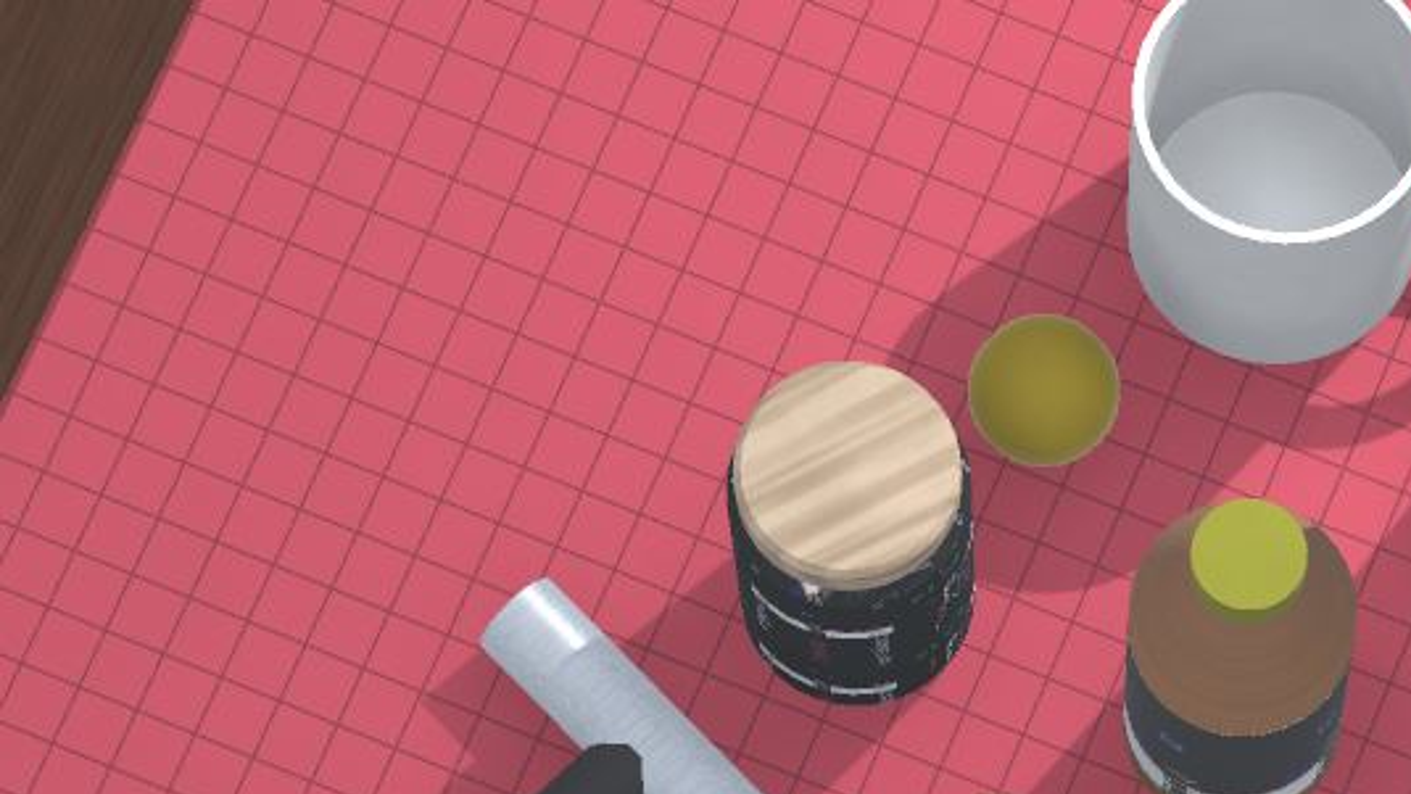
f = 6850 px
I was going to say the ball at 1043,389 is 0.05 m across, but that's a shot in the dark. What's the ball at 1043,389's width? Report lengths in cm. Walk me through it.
Depth ≈ 190.9 cm
Opposite edges: (991, 337), (1096, 442)
Span in the image = √((1096 - 991)² + (442 - 337)²) = 148 px
Real span = depth · span in the image / focal length = 190.9 · 148 / 6850 = 4.1 cm
